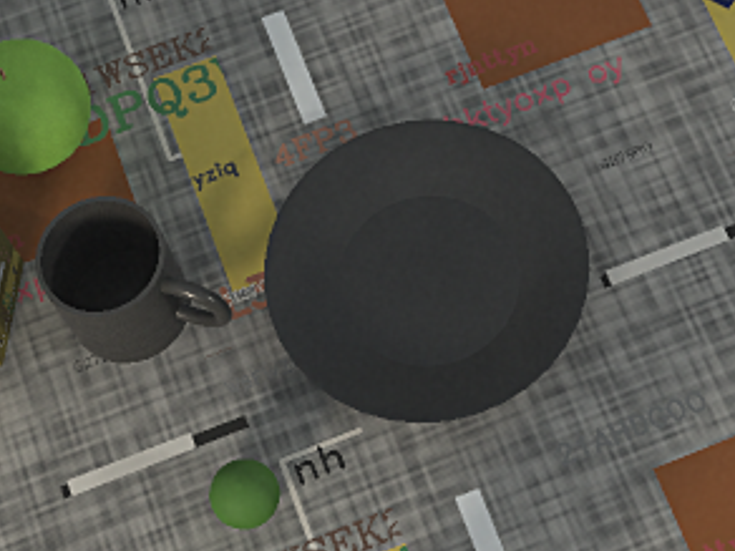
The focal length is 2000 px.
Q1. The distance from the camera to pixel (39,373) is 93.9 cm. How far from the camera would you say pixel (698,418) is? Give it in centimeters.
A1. 89.8

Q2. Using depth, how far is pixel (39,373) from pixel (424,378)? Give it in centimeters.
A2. 18.1

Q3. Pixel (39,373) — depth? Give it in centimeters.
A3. 93.9

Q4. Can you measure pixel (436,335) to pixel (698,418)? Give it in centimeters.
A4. 12.6

